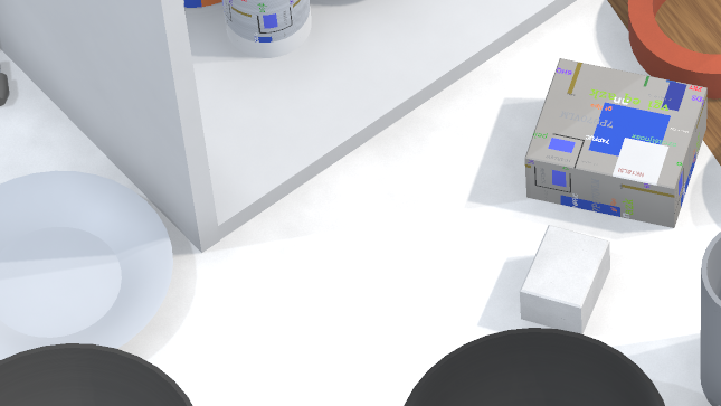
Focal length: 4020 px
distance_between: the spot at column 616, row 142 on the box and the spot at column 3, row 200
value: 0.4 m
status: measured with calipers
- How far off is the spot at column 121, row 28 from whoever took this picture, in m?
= 2.5
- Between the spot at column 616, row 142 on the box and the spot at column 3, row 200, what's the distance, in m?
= 0.4
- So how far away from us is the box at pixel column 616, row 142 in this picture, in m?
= 2.6
